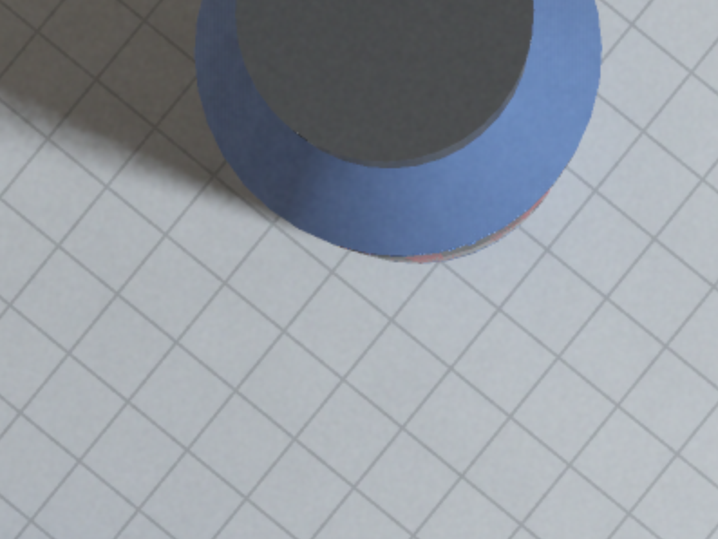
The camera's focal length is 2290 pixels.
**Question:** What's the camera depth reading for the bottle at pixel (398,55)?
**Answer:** ~9 inches.

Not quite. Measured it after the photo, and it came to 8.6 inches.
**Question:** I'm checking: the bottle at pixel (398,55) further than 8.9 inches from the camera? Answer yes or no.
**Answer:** No.

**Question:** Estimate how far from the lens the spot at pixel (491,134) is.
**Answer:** ~9.3 inches.

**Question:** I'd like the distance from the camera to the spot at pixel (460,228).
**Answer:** ~9.8 inches.

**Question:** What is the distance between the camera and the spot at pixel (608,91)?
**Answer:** ~13.1 inches.

